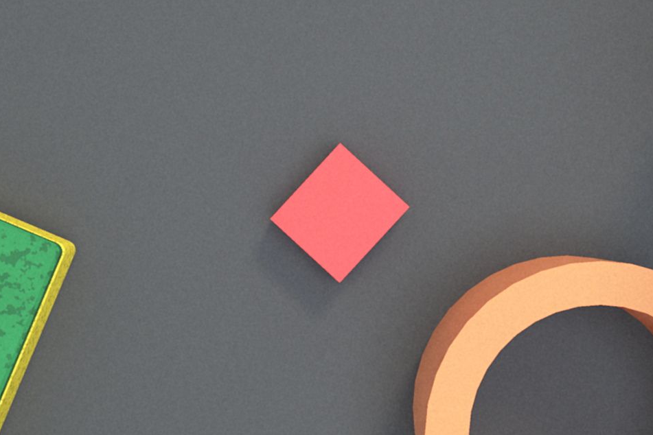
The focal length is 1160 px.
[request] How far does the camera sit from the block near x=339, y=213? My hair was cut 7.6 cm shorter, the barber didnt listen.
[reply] 36.7 cm
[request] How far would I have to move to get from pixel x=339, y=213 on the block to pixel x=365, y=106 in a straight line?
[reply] 4 cm
